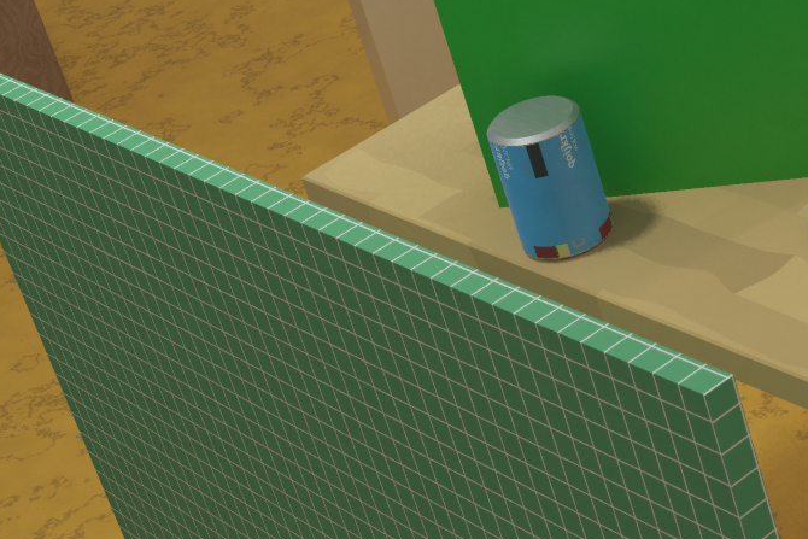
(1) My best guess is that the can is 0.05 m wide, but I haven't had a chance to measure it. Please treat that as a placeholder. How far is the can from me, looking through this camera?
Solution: Approximately 1.91 m.
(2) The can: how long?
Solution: I'd say 0.13 m.
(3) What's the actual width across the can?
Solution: About 0.07 m.
